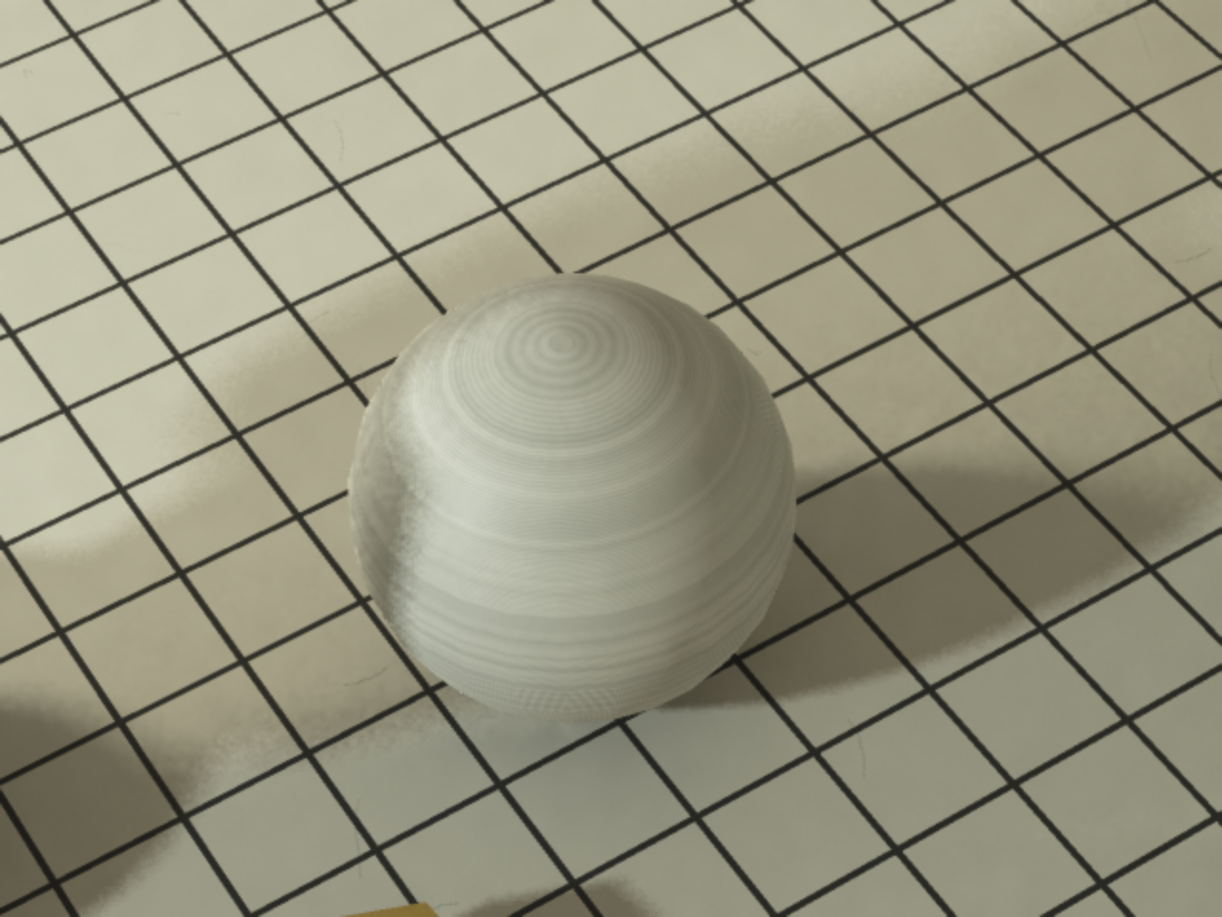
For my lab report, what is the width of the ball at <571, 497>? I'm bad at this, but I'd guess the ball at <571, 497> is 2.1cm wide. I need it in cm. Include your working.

Depth ~ 47.0 cm
Opposite edges: (414, 340), (730, 656)
Size in the image = sqrt((730 - 414)**2 + (656 - 340)**2) = 447 px
Focal length ~ 3230 px
True size = depth * size in the image / focal length = 47.0 * 447 / 3230 = 6.5 cm
